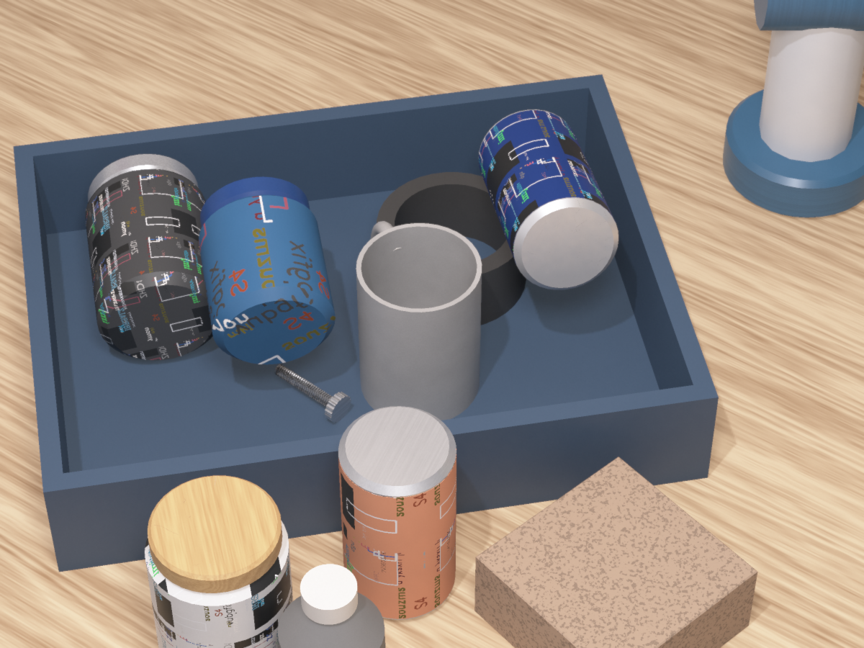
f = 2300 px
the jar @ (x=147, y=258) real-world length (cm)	14
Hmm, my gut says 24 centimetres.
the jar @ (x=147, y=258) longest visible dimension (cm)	14
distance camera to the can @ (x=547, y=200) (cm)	139
